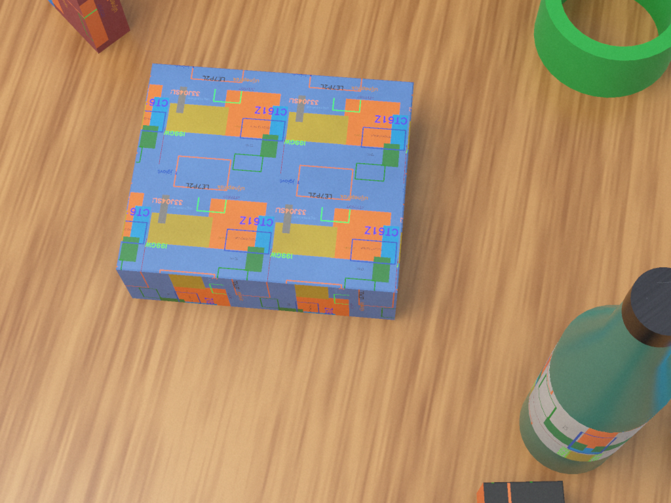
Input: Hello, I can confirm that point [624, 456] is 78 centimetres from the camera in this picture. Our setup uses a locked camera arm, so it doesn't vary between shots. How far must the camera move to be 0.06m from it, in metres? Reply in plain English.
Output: That would be 0.72m.
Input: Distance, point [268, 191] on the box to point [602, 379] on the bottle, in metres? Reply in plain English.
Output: I get 0.29m.
